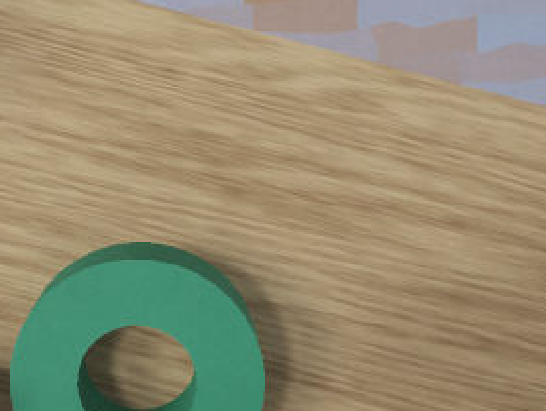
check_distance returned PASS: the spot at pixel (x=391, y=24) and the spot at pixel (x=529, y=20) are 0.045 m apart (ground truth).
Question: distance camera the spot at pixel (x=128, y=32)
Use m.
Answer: 0.271 m

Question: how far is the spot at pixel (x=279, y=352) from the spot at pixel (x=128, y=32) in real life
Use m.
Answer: 0.122 m

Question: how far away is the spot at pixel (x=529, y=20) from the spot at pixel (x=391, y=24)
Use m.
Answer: 0.045 m

